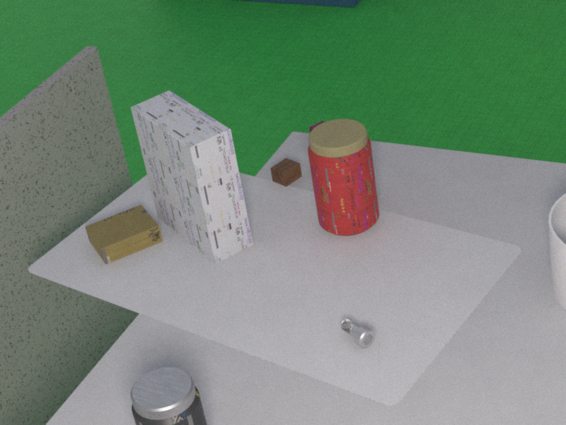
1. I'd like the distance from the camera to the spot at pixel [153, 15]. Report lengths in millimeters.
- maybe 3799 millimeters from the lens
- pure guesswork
It's 4375 millimeters away.
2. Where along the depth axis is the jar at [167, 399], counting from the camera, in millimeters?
It's about 1145 millimeters away.
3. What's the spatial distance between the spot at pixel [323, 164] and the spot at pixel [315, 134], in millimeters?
Close to 46 millimeters.
